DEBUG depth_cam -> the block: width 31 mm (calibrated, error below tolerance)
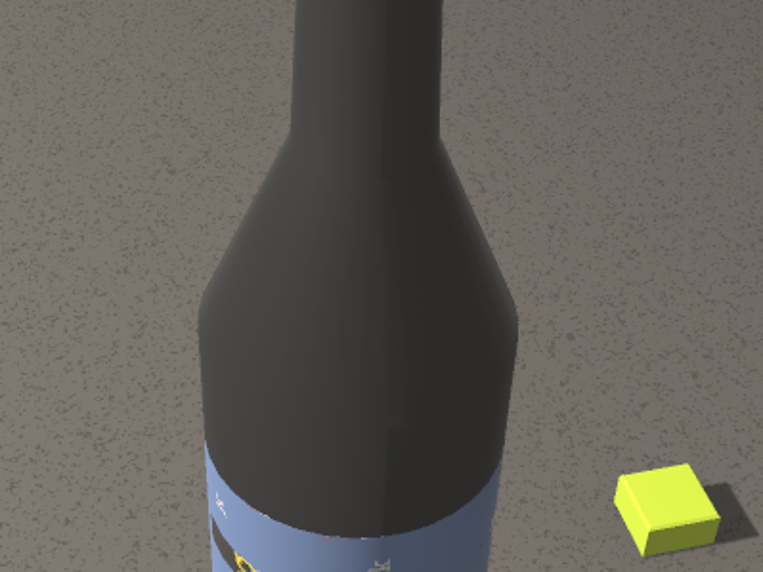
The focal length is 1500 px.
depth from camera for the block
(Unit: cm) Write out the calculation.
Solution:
Actual span ~ 3.1 cm (from the question)
Endpoints: (623, 518), (710, 500)
Span in the image = sqrt((710 - 623)**2 + (518 - 500)**2) = 89 px
Distance = focal length * actual span / span in the image = 1500 * 3.1 / 89 = 52.2 cm
